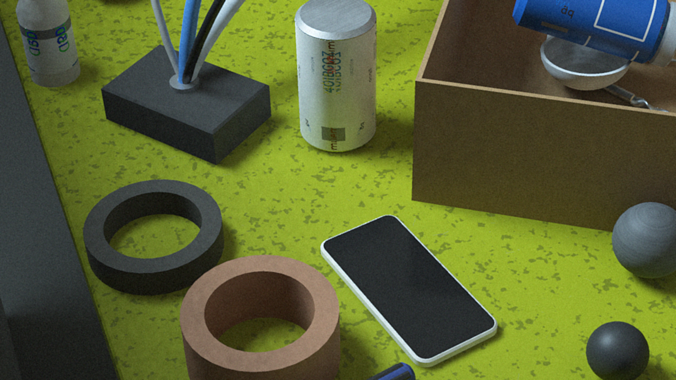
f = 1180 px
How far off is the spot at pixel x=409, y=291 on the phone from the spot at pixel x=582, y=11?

Roughly 29.6 cm.

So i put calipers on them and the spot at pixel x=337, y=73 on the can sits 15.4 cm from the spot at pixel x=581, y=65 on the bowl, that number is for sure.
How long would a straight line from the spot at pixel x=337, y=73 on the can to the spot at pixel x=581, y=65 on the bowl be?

15.4 cm.

